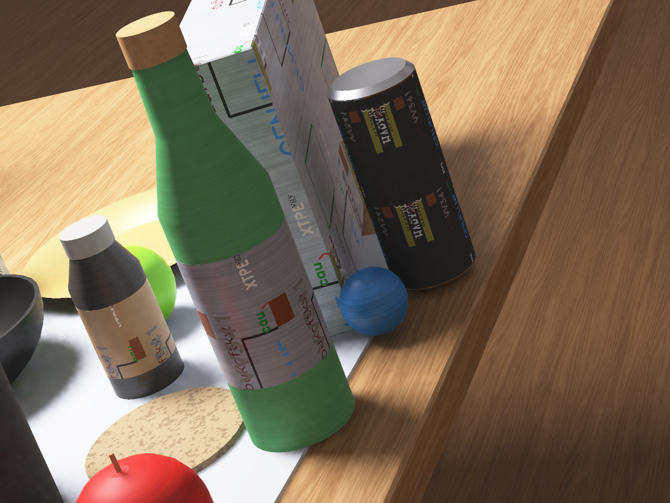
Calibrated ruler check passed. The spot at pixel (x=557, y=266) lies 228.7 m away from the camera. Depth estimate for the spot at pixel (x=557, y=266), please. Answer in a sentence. About 228.7cm, going by the photo. Is 228.7 m a typo?
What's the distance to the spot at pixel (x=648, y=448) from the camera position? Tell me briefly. Somewhere near 178.5cm.
